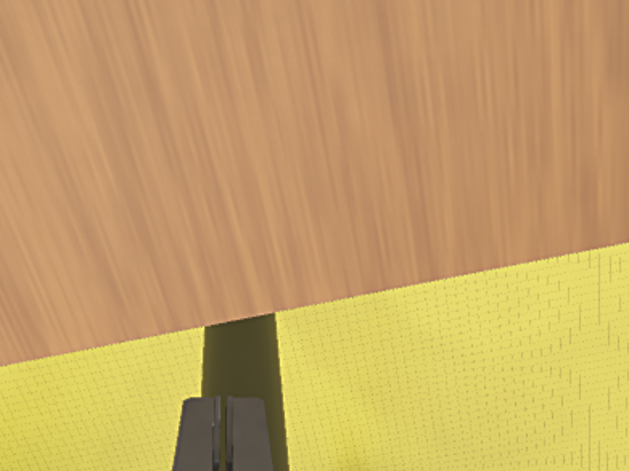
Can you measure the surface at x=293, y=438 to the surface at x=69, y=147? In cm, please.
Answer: 125
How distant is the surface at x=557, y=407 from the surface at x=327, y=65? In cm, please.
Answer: 134
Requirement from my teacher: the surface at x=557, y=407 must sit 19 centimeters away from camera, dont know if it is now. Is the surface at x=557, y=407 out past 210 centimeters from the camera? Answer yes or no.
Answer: no
